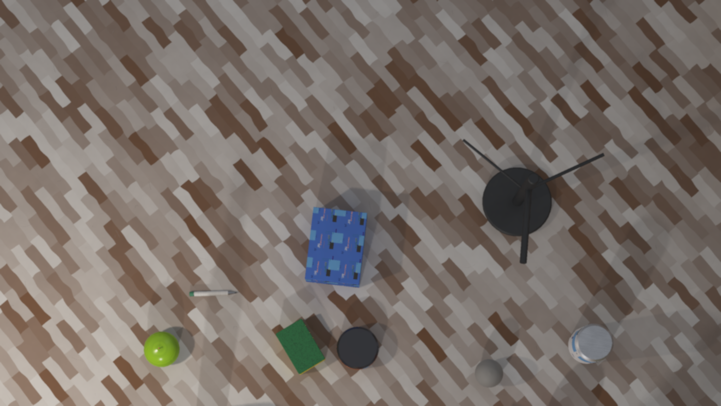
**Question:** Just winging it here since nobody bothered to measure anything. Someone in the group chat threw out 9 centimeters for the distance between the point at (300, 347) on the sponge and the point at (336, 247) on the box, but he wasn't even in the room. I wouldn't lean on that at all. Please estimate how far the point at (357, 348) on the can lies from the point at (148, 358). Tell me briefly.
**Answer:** The distance is about 42 centimeters.

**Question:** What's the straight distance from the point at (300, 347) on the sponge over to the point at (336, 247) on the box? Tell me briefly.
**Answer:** It comes to 21 centimeters.

